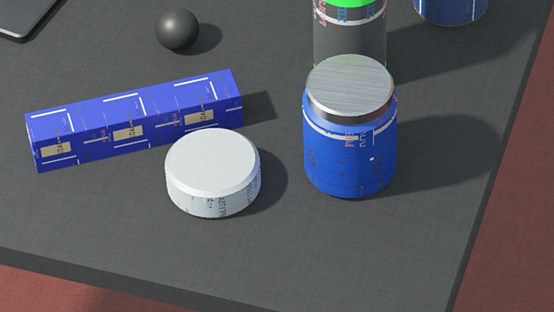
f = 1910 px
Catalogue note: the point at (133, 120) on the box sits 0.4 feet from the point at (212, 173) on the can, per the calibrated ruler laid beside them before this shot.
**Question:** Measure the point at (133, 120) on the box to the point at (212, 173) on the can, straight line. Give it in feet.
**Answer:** 0.4 feet

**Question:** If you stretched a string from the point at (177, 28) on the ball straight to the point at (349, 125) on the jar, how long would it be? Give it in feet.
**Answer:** Approximately 1.1 feet

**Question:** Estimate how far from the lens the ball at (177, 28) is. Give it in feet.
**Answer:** Approximately 7.6 feet

